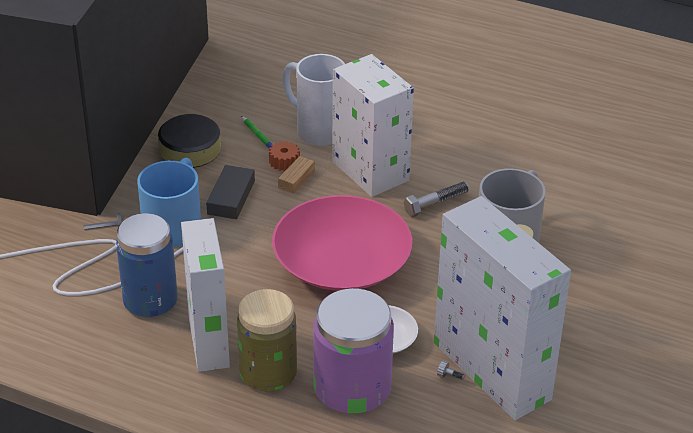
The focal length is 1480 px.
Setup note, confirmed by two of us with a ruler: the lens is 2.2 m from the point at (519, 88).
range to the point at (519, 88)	2.2 m
